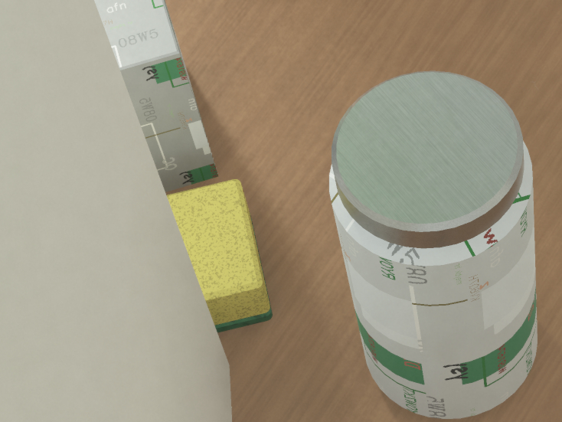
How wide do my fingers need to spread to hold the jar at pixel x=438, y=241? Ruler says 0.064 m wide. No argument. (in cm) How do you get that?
True span = 6.4 cm (given)
There's nothing to calculate: the width is 6.4 cm.
